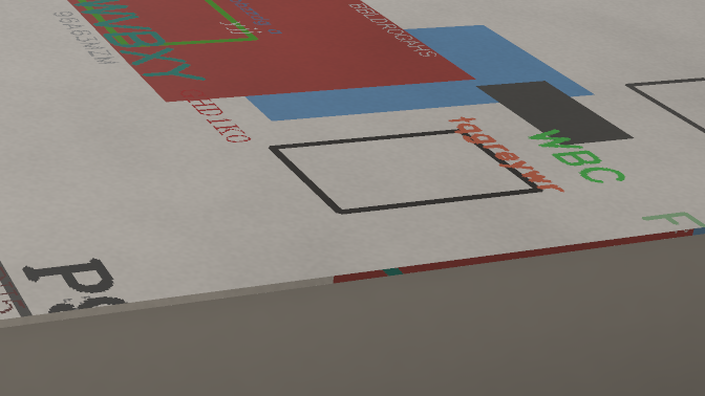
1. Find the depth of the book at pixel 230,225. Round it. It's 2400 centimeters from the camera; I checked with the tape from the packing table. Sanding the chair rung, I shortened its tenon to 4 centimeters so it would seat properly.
That 2400 centimeters doesn't fit this picture. I'd estimate 18 centimeters.
